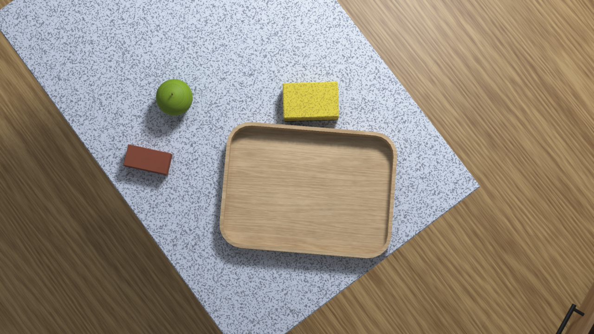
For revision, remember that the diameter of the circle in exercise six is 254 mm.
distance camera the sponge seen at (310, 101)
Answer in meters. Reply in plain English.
Roughly 1.97 m.

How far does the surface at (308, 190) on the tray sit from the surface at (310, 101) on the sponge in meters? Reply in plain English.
Close to 0.16 m.

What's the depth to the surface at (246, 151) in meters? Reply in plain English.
About 2 m from the camera.

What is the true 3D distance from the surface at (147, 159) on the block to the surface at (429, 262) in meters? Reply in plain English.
Approximately 0.97 m.

